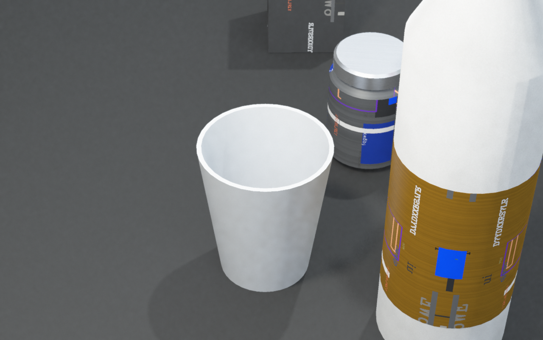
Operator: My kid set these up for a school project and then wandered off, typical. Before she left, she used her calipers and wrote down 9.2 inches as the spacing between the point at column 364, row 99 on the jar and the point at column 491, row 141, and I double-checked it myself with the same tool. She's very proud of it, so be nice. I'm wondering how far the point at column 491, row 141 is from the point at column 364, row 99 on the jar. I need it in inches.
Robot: 9.2 inches
